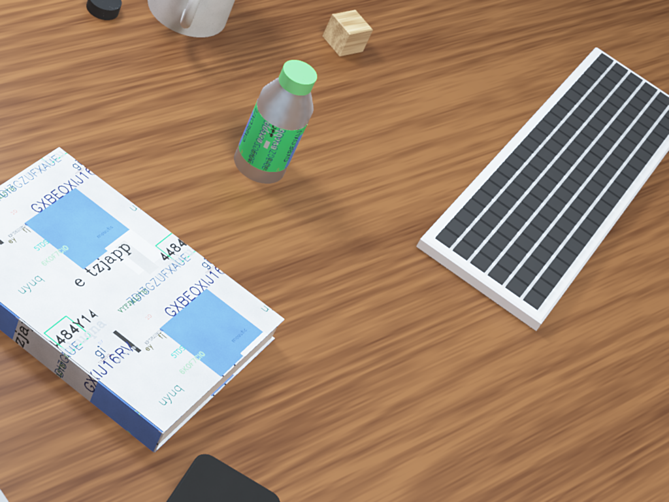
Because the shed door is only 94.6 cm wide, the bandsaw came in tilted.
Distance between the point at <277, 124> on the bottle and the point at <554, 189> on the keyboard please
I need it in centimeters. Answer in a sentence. A string stretched from the point at <277, 124> on the bottle to the point at <554, 189> on the keyboard would measure 31.4 cm.
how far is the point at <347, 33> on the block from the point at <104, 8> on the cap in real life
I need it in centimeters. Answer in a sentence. As the crow flies, the point at <104, 8> on the cap to the point at <347, 33> on the block is 24.1 cm.
